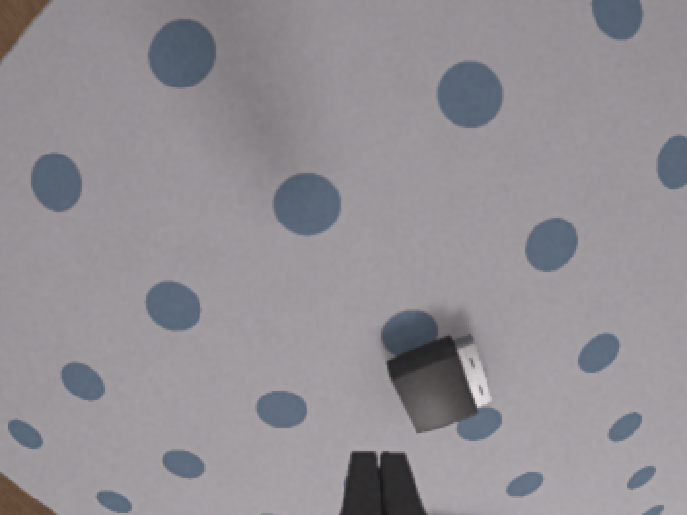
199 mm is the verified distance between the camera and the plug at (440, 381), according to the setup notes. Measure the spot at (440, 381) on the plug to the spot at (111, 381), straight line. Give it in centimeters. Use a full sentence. Between the spot at (440, 381) on the plug and the spot at (111, 381), the distance is 15.8 centimeters.
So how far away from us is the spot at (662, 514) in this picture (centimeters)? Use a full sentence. The camera sees the spot at (662, 514) at a depth of 29.7 centimeters.
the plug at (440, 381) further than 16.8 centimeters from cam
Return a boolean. true
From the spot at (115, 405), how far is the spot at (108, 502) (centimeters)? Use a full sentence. Measured in 3D, the distance from the spot at (115, 405) to the spot at (108, 502) is 9.6 centimeters.
